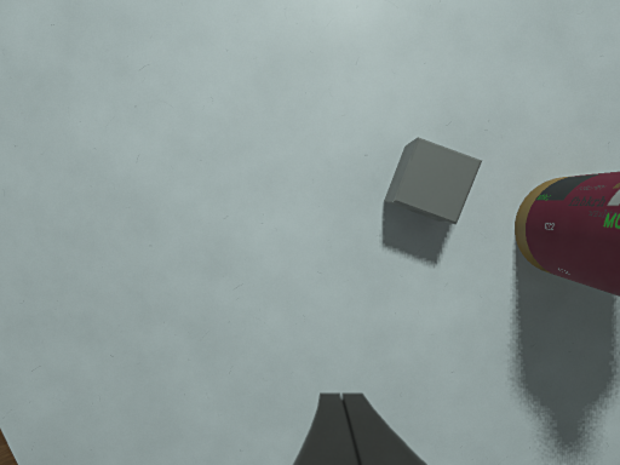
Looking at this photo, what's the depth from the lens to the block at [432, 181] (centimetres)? 22.8 cm
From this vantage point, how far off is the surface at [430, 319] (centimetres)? 27.6 cm
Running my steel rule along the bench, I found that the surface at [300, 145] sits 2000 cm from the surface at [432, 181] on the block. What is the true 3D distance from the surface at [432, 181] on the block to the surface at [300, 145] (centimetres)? It looks closer to 9.5 cm, so I'd double-check that 2000 cm.
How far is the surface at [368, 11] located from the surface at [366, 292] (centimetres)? 19.4 cm
